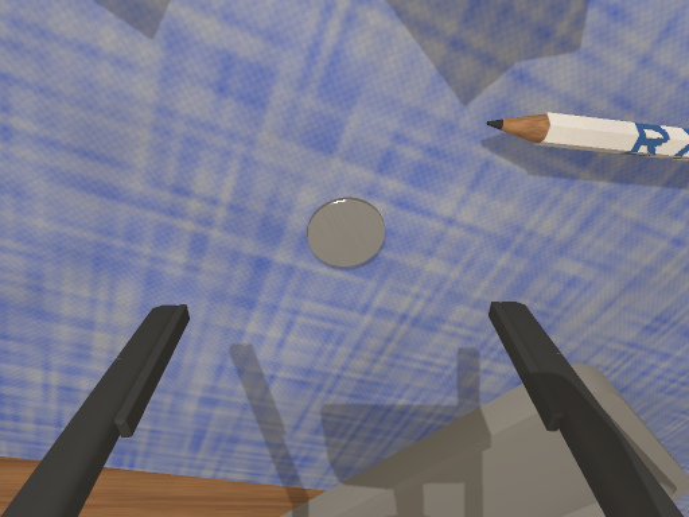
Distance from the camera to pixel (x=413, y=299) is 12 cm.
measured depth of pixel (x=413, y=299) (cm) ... 12
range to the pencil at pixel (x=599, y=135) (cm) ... 9
